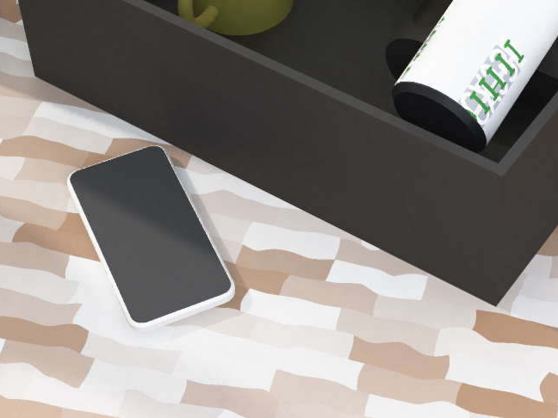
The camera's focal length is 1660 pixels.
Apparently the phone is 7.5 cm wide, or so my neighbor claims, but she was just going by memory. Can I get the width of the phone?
Looks like 6.9 cm.
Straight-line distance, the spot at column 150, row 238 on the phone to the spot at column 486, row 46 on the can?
Just about 25.4 cm.
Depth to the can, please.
I'd say 98.3 cm.
